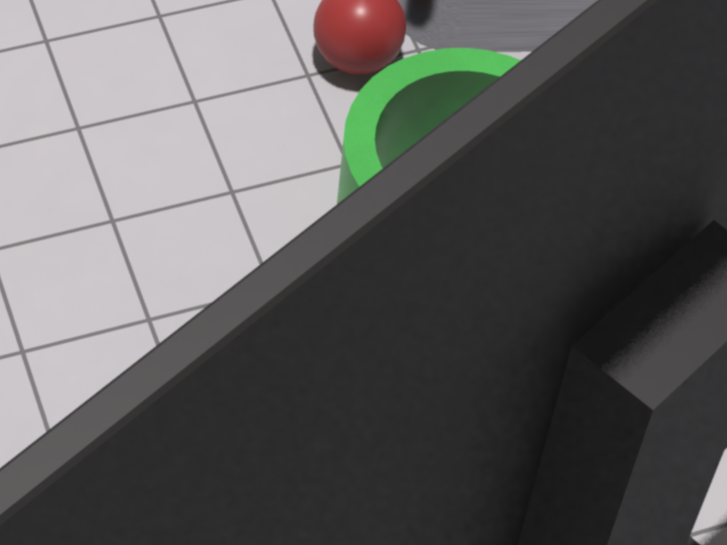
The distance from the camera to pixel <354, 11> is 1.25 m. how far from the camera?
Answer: Using the given value, 1.25 m.
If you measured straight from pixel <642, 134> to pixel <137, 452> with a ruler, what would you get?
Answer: It comes to 0.21 m.
